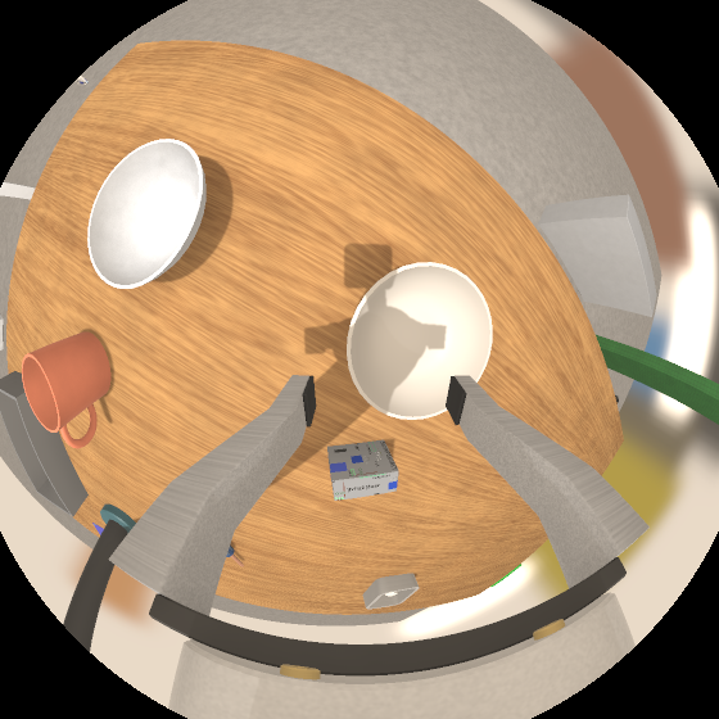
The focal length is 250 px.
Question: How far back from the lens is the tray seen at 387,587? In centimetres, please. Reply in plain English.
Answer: Roughly 36 centimeters.

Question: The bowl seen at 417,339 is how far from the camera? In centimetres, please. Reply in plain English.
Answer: About 23 centimeters from the camera.

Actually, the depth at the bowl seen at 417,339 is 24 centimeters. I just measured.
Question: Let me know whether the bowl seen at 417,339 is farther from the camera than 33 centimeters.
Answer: No.

